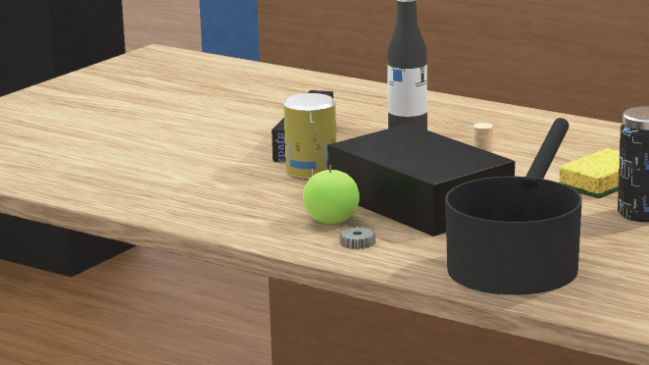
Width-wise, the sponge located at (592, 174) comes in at 0.08 metres.
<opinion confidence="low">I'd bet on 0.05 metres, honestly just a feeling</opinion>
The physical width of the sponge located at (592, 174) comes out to 0.08 metres.
